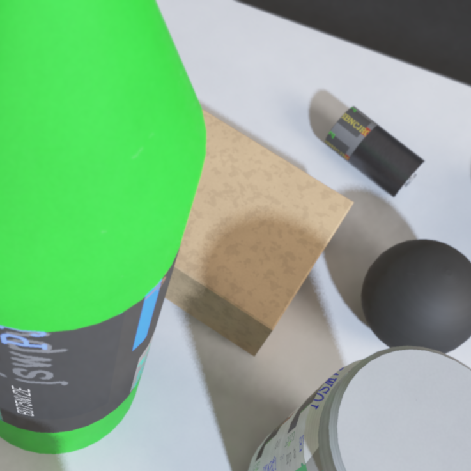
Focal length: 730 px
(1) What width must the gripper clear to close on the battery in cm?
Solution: 2.5 cm
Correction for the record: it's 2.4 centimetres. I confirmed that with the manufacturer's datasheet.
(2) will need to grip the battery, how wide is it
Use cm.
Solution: 2.4 cm
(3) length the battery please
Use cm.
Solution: 4.9 cm
